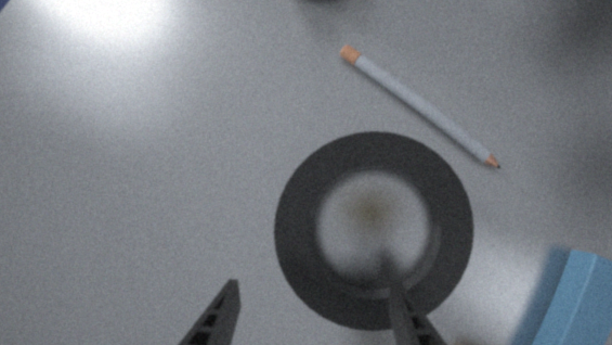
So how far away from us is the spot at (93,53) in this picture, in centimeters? 27.6
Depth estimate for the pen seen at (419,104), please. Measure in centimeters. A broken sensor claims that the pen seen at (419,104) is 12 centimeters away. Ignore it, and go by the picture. 21.1
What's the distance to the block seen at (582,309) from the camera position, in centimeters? 15.7
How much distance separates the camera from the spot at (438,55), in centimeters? 22.1
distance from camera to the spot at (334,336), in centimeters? 21.5
